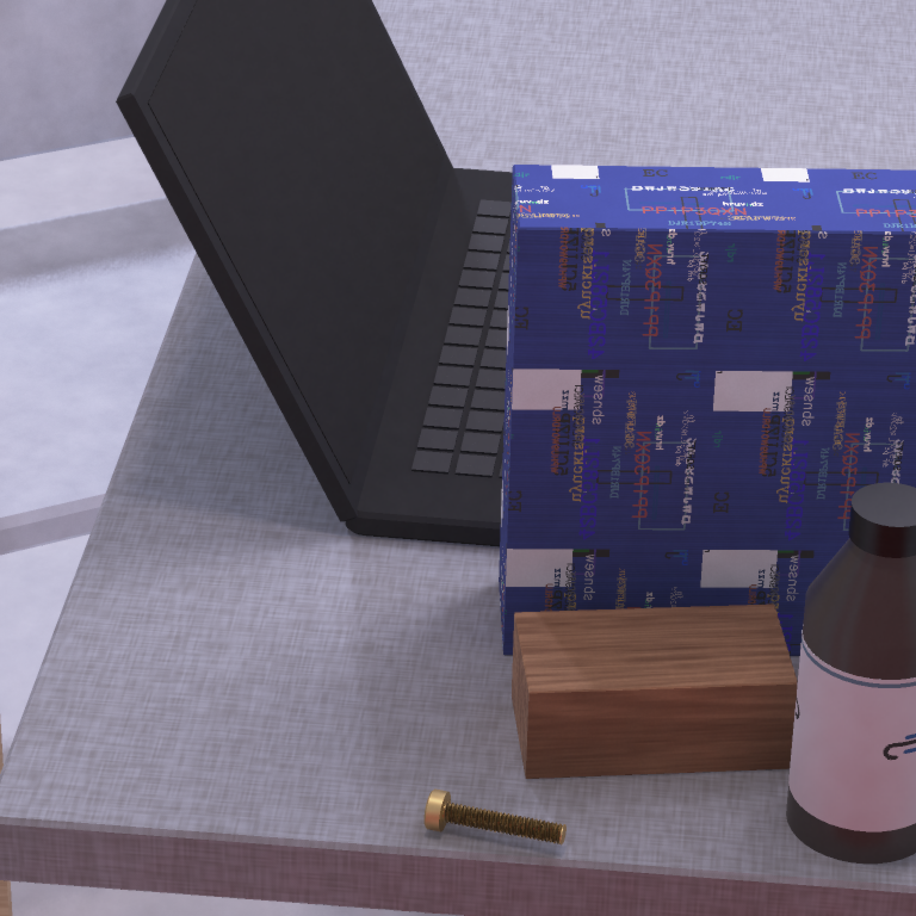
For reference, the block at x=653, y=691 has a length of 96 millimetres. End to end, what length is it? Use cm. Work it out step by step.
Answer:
Actual size ≈ 9.6 cm (your figure)
There's nothing to calculate: the length is 9.6 cm.
